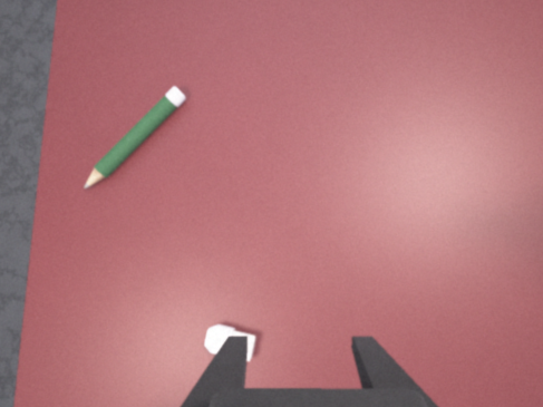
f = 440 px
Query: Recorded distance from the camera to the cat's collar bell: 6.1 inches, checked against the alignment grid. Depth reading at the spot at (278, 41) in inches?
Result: Around 15.2 inches.
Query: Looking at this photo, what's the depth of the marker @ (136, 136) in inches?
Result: Depth: 14.8 inches.
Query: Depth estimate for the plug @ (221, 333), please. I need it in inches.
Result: Roughly 13.4 inches from the viewpoint.
